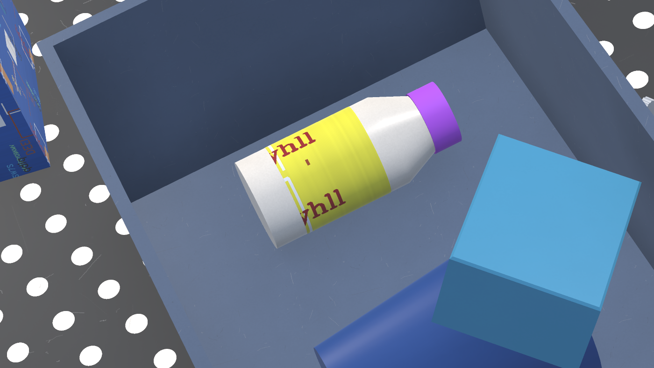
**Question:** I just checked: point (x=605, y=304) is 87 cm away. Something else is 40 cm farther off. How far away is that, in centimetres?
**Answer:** 127

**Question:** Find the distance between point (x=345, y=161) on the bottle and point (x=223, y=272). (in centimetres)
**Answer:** 7.6

